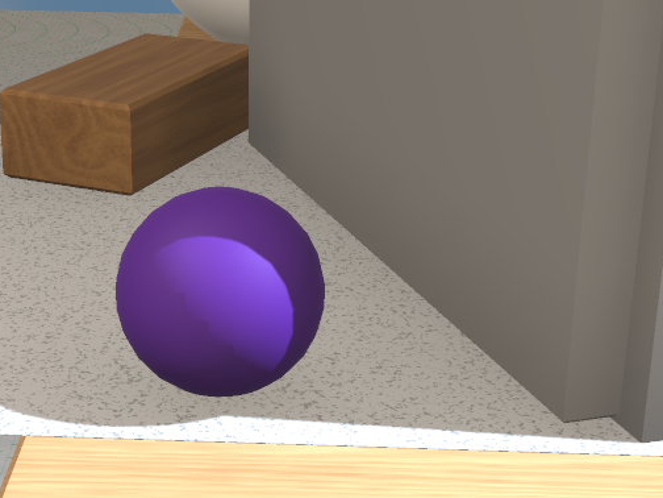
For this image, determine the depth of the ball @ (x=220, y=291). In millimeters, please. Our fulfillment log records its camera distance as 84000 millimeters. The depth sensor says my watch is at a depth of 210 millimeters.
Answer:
That 84000 millimeters doesn't fit this picture. I'd estimate 328 millimeters.
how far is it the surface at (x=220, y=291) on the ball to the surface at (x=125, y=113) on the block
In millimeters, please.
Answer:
About 169 millimeters
